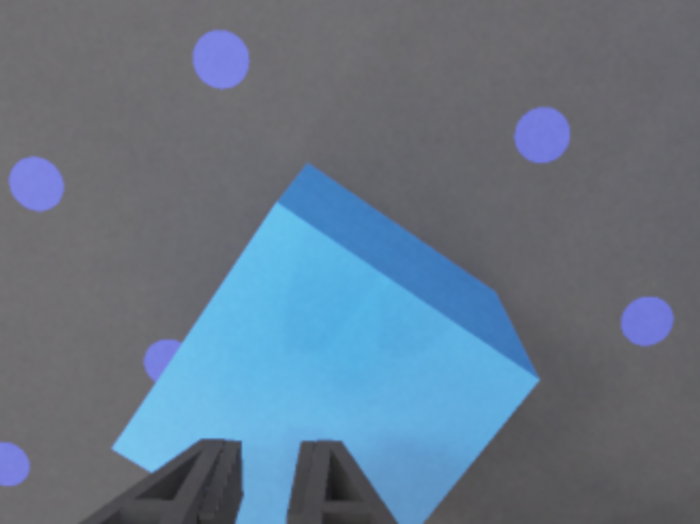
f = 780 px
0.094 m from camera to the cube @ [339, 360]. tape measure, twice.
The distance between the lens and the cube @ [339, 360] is 0.094 m.
